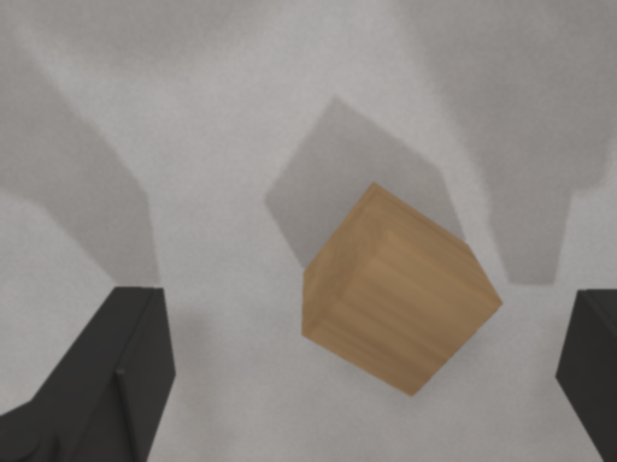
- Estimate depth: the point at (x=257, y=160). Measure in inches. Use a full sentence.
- The distance from the camera to the point at (x=257, y=160) is 4.3 inches.
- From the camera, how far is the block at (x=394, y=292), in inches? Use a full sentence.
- The distance from the camera to the block at (x=394, y=292) is 3.6 inches.
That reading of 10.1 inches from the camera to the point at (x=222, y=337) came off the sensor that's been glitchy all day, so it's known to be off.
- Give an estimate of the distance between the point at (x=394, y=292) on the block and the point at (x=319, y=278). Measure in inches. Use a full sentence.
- In the real scene, the point at (x=394, y=292) on the block and the point at (x=319, y=278) are separated by 0.7 inches, point to point.
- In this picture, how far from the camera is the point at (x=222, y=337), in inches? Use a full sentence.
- The z-distance from the camera to the point at (x=222, y=337) is 5 inches.
